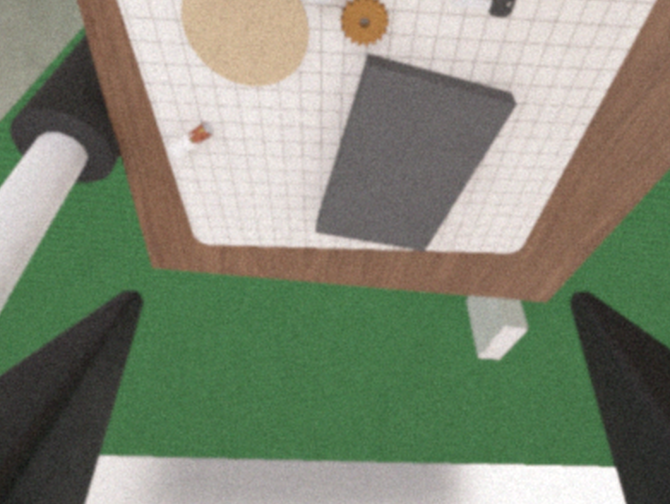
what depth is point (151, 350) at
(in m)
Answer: 2.553
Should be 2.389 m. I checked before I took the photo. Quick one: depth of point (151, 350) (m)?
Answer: 2.389
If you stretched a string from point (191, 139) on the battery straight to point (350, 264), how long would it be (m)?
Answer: 0.254
